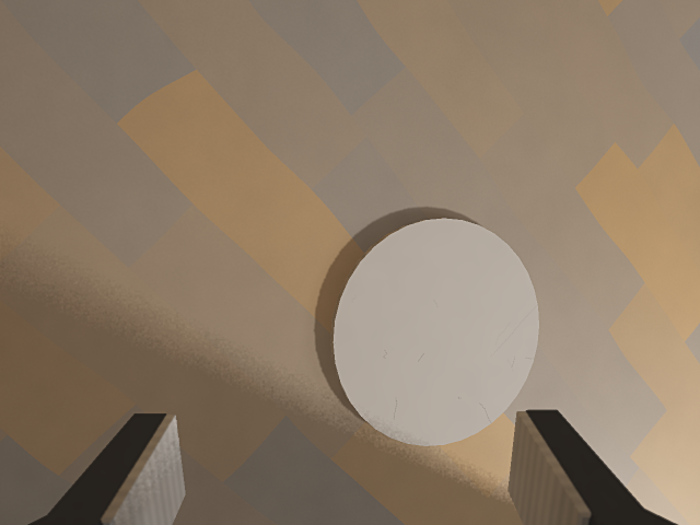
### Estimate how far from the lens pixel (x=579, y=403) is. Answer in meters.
About 0.214 metres

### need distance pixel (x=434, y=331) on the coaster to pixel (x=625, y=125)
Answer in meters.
About 0.134 metres

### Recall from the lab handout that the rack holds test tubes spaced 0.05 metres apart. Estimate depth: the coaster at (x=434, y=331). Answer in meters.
About 0.185 metres

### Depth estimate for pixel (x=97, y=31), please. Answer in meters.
About 0.147 metres

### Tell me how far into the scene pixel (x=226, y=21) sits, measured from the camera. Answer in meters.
About 0.158 metres

